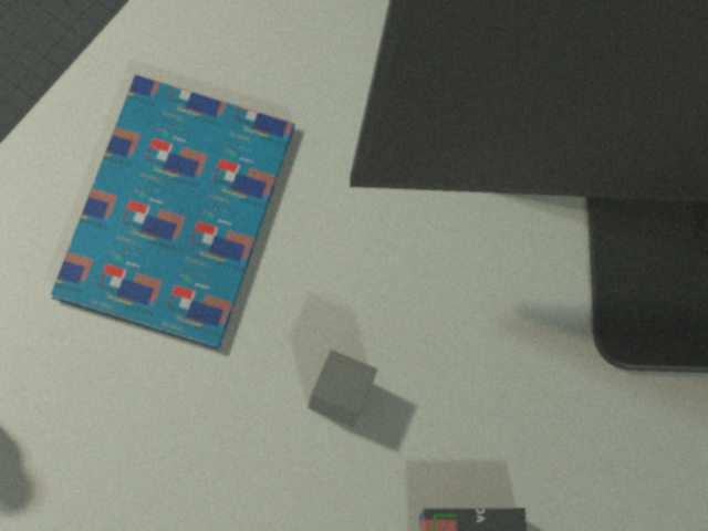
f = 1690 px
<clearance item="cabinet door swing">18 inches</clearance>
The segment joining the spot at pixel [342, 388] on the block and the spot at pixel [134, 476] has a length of 6.2 inches.
